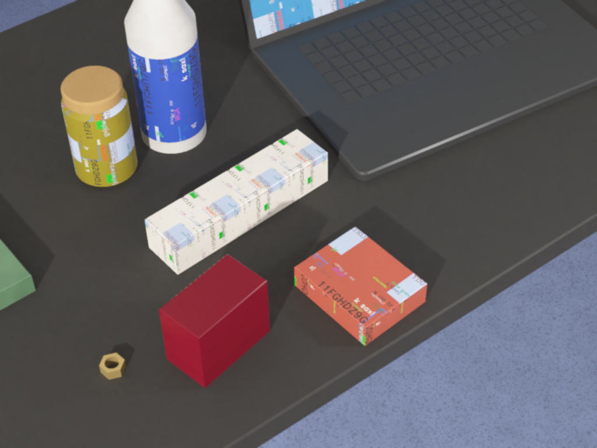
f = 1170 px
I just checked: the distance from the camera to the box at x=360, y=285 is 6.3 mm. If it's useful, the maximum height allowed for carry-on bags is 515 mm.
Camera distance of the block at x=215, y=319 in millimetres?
approximately 966 mm

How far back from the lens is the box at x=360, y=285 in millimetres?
I think there's been a mix-up: it looks like 1046 mm, not 6.3 mm.

